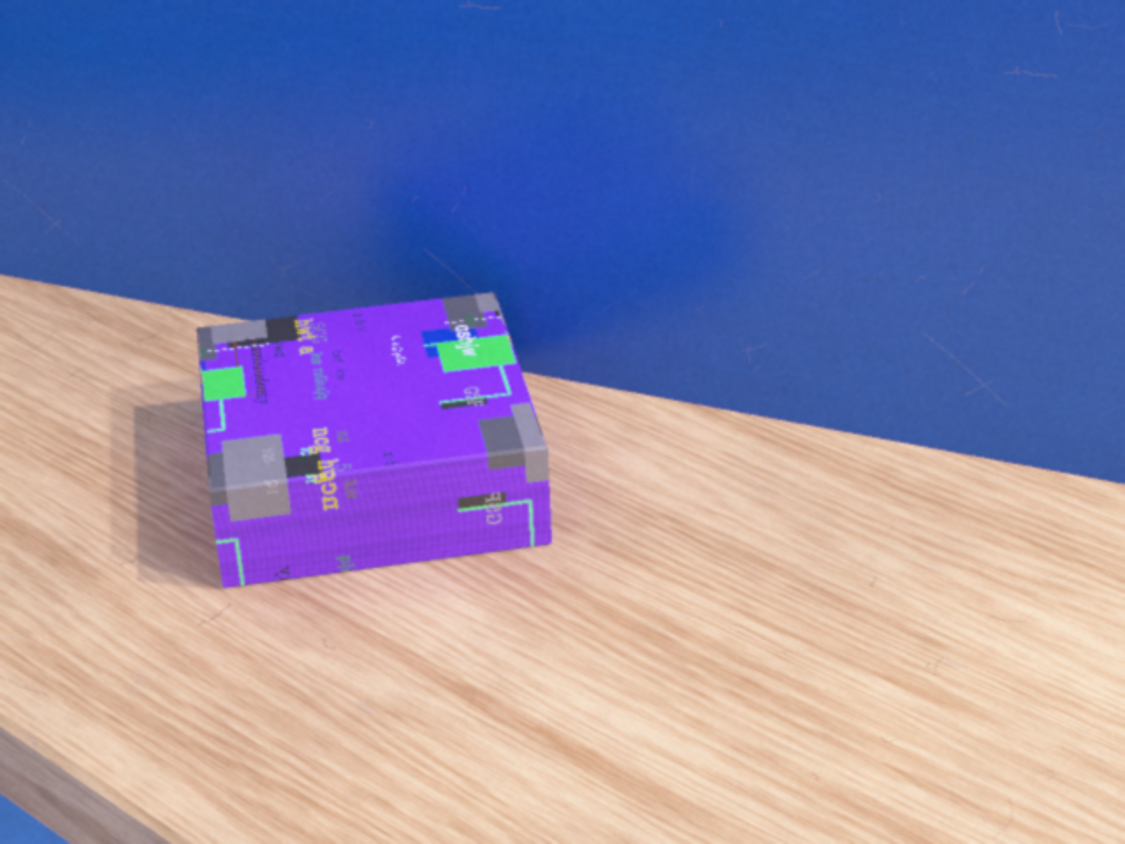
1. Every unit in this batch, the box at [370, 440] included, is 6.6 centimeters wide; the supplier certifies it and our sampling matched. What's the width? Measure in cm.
6.6
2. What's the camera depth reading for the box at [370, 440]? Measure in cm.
41.5
